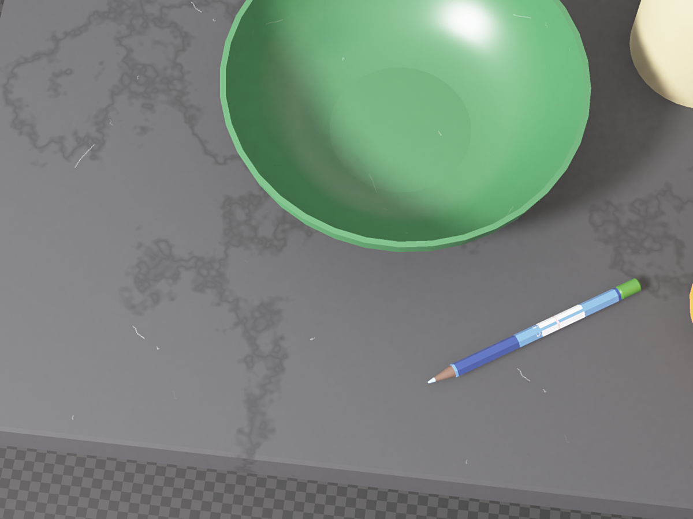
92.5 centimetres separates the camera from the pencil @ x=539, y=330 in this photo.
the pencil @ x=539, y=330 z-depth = 92.5 centimetres
